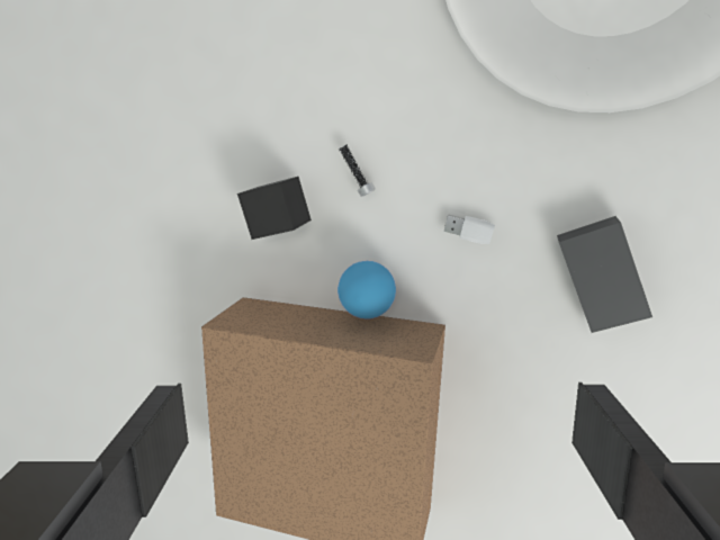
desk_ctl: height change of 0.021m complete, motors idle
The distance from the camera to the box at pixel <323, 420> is 0.38m.
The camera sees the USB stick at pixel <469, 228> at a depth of 0.365m.
